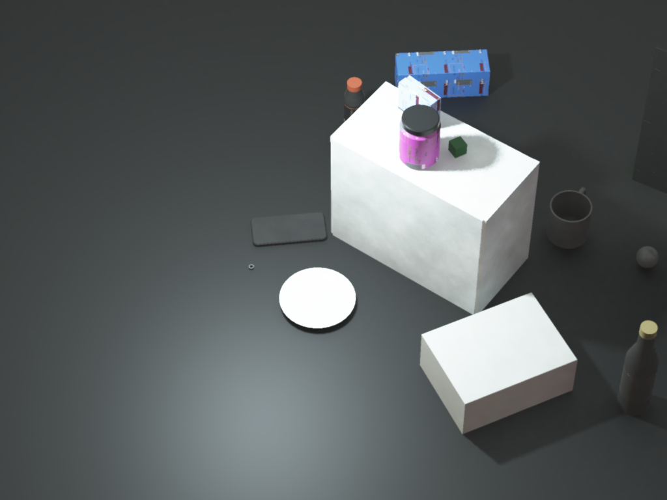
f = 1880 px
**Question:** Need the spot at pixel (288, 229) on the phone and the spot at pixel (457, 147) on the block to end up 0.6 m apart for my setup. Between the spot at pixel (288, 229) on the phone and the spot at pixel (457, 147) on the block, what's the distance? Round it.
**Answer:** 0.4 m

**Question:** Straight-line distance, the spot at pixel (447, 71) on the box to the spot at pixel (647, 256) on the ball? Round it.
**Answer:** 0.6 m

